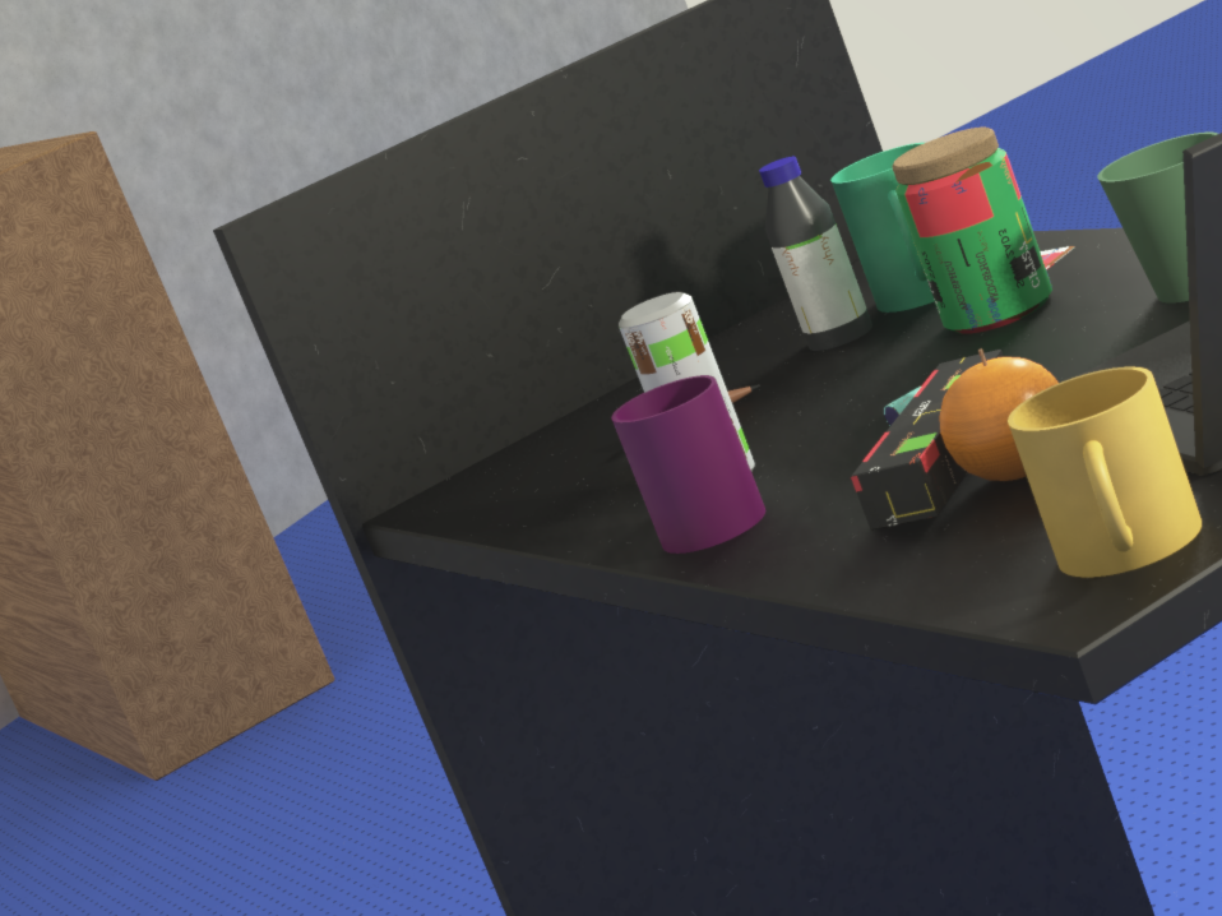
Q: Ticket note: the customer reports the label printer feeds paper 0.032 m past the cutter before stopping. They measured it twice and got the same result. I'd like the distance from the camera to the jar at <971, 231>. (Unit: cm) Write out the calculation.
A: Real span ~ 14.3 cm
Endpoints: (939, 138), (1003, 324)
Apparent span = sqrt((1003 - 939)**2 + (324 - 138)**2) = 197 px
Focal length ~ 2620 px
Distance = focal length * real span / apparent span = 2620 * 14.3 / 197 = 190.2 cm
